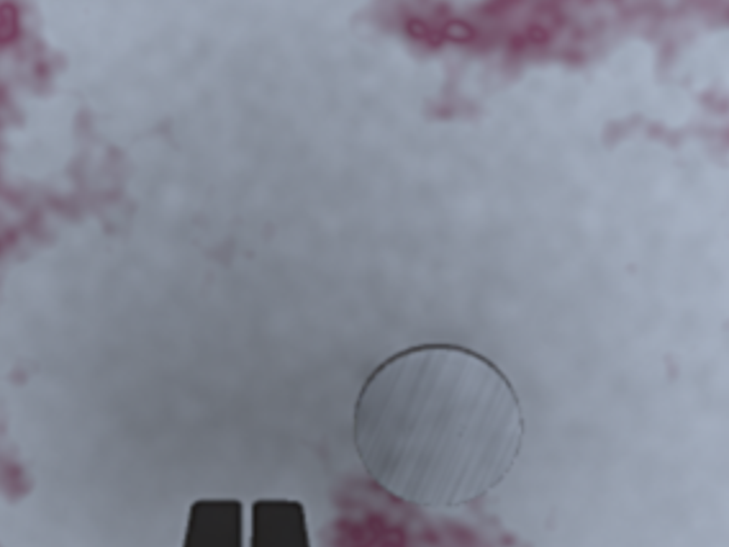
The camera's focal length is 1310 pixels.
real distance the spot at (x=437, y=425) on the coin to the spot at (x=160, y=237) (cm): 4.2
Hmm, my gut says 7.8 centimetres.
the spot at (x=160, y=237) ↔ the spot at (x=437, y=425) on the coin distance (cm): 4.2
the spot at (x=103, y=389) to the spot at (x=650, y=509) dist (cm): 7.2
